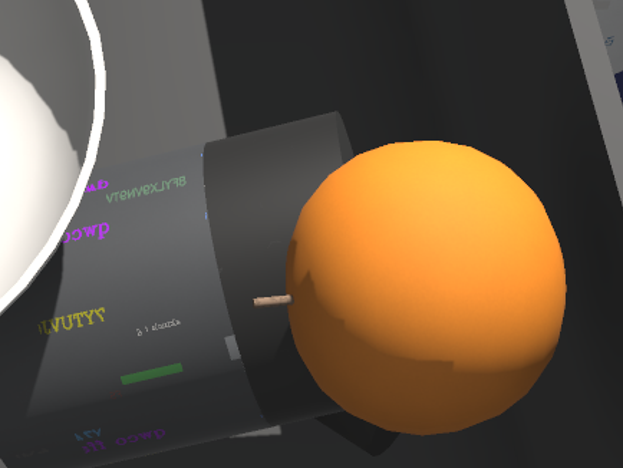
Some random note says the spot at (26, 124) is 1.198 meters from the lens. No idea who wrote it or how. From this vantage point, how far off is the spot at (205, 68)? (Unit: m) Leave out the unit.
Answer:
0.71
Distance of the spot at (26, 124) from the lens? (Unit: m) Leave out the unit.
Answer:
0.521
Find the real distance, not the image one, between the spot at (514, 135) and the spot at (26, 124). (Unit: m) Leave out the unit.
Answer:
0.148
